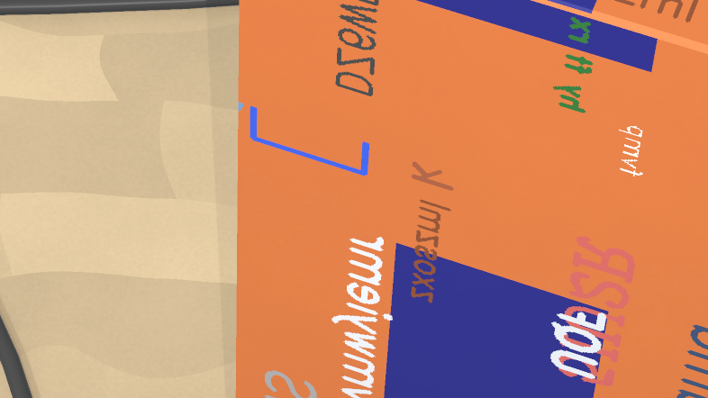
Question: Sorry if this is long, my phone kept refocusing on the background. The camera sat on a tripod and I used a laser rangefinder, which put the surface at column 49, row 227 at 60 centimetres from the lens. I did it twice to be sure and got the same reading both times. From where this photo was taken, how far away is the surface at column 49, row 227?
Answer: 60 centimetres

